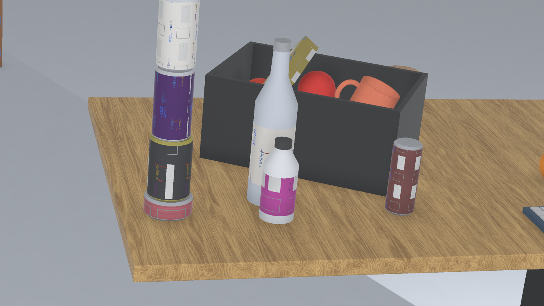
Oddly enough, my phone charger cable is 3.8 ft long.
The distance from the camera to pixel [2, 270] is 11.2 ft.
